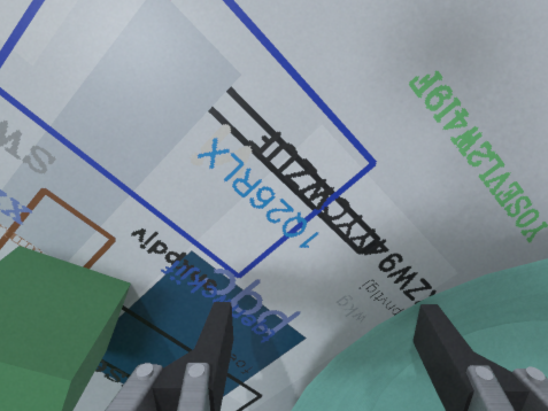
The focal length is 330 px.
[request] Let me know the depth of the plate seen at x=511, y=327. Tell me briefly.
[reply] 16.3 centimeters or so.
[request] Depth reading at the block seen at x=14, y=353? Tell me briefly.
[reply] Depth: 11.2 centimeters.
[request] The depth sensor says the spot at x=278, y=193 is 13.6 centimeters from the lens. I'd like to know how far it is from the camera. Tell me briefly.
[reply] It's 13.6 centimeters, as stated.
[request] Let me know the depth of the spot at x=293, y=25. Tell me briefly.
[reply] The depth is 10.9 centimeters.
